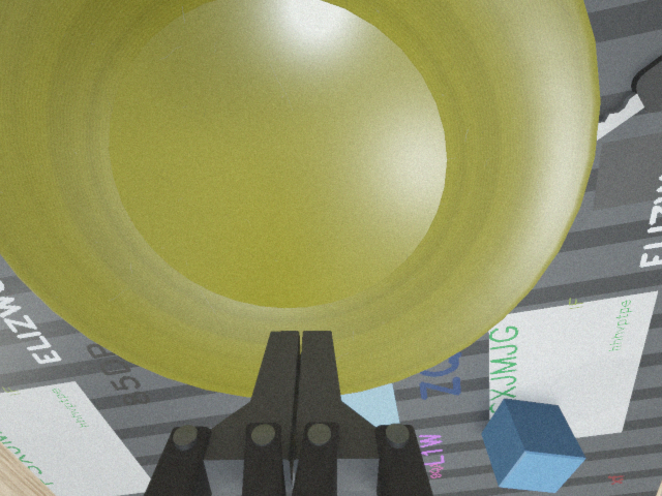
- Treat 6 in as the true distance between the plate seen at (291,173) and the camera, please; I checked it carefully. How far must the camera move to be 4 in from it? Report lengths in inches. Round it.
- 2 in
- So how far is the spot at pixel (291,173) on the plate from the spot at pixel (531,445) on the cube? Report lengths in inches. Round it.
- 6 in
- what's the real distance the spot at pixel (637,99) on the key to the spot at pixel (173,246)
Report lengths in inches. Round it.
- 7 in
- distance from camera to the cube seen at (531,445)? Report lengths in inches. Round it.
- 8 in
